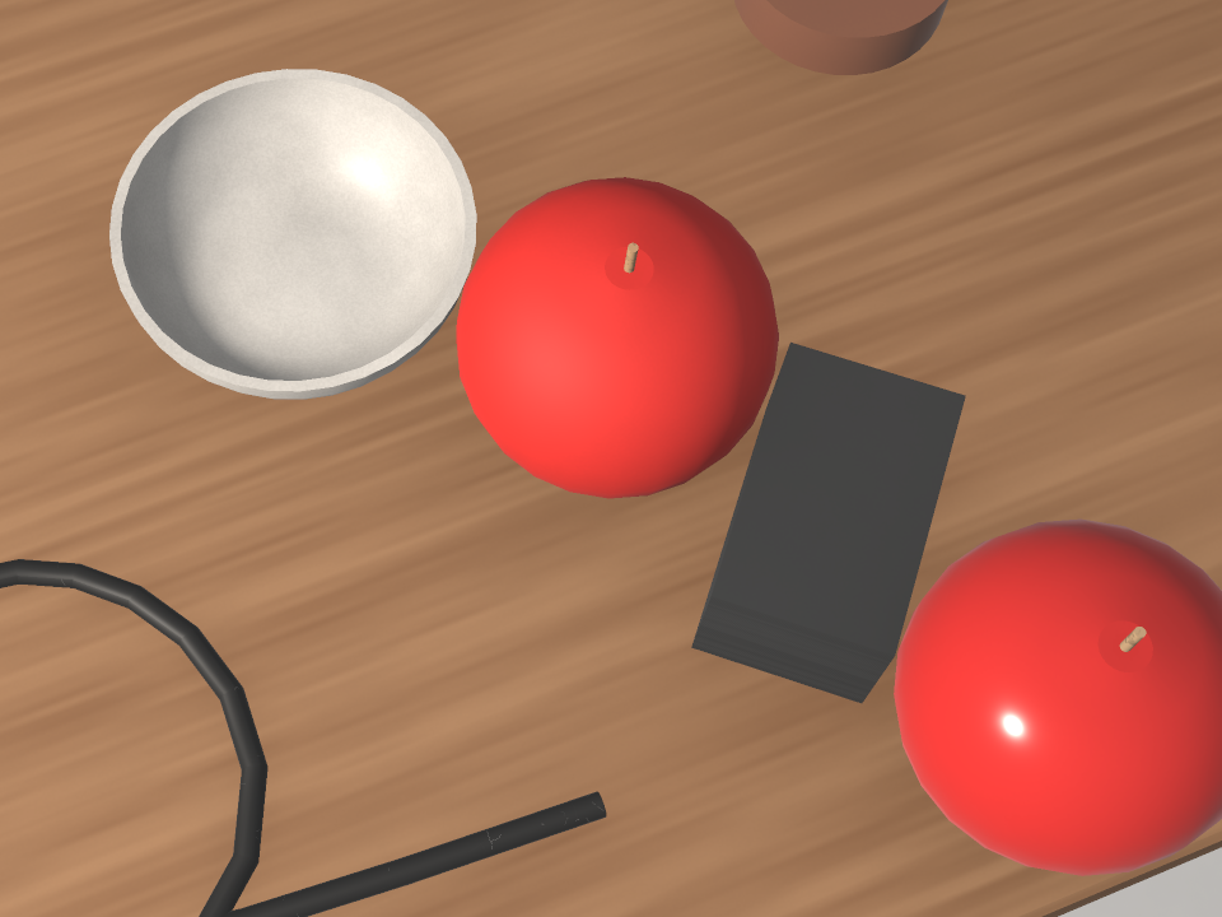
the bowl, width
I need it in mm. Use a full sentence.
The span of the bowl from edge to edge is 97 mm.
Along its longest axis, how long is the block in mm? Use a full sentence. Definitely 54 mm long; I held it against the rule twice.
The longest visible dimension of the block is 54 mm.
